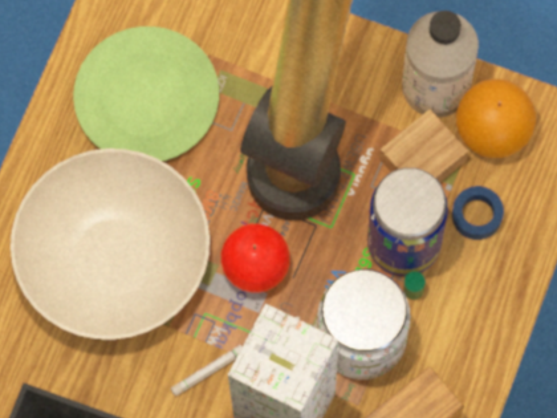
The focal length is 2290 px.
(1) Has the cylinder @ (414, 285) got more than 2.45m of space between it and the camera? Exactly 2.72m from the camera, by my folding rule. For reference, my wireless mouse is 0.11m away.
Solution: yes
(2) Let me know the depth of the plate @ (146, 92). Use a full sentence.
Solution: In camera coordinates, the plate @ (146, 92) has a depth of 2.83m.
